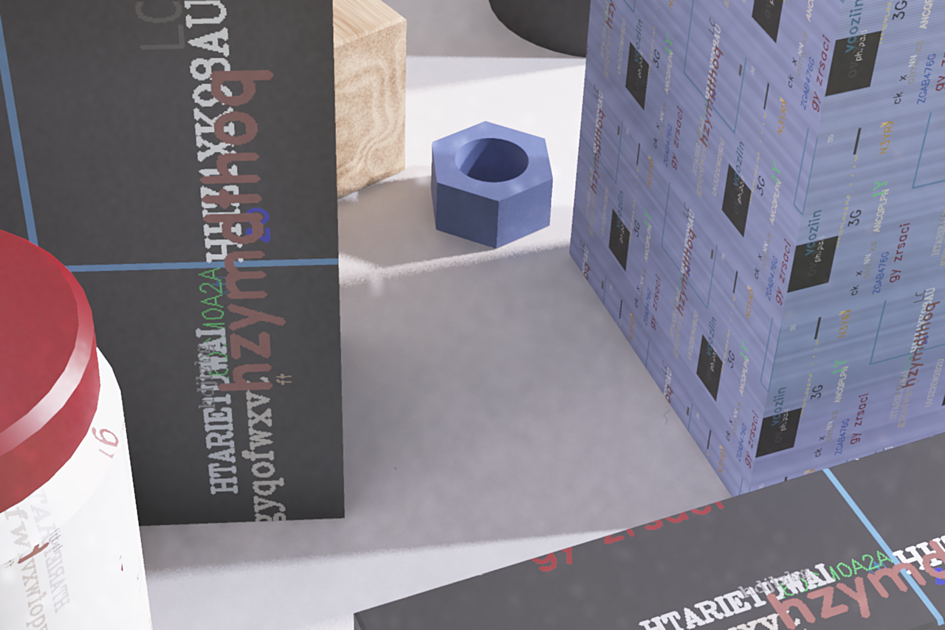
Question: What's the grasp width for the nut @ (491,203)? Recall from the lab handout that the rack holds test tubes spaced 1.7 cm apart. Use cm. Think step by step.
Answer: Depth: about 50.2 cm
Edges: (431, 184), (552, 184)
Size in the image = 552 - 431 = 121 px
Focal length: about 1840 px
Actual size = depth * size in the image / focal length = 50.2 * 121 / 1840 = 3.3 cm
